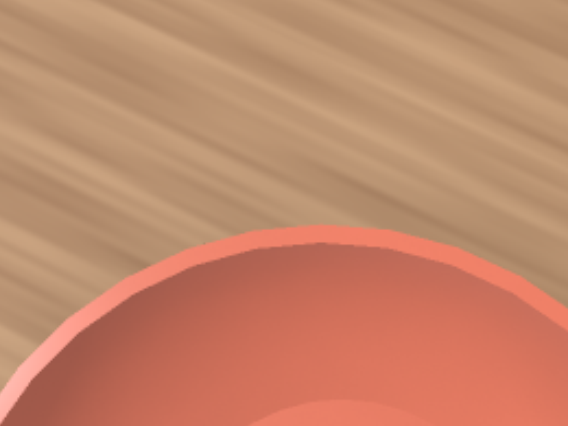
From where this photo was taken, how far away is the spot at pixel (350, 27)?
Estimated at 216 mm.

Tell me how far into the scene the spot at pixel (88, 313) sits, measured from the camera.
Looks like 181 mm.

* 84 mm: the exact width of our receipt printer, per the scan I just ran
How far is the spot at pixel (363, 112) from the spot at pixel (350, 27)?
It's about 18 mm.

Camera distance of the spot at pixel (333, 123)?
215 mm, roughly.

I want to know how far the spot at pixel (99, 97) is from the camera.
224 mm.

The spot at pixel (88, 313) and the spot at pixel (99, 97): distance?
Looks like 59 mm.

